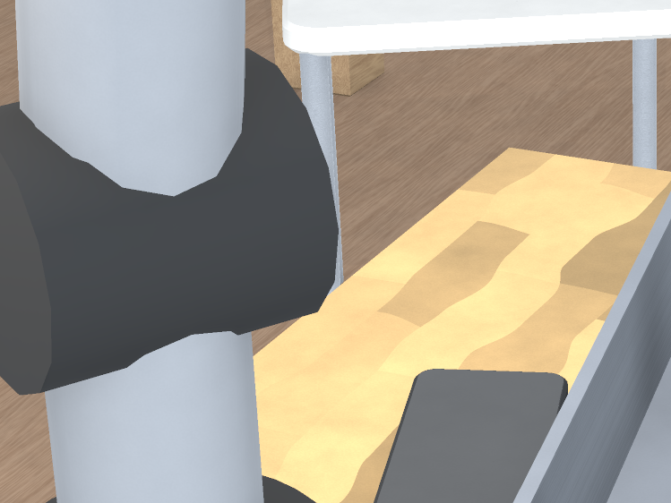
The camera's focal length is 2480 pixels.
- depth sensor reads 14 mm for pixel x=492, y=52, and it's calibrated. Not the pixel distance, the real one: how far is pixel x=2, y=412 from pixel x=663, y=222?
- 1690 mm
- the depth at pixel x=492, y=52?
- Roughly 3727 mm. The 14 mm figure must have the wrong number or unit.
